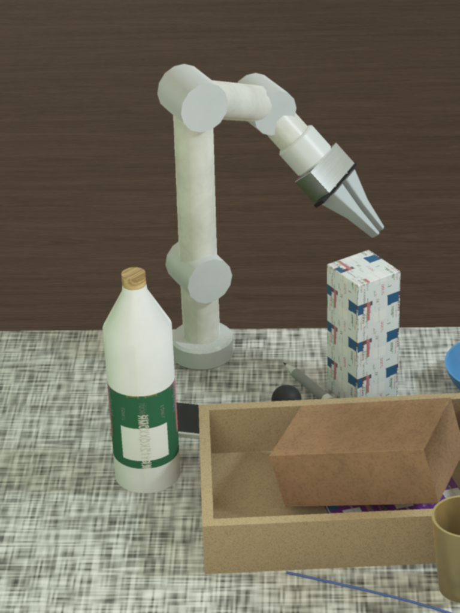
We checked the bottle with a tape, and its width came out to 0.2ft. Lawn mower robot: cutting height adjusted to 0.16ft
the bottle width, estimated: 0.2ft
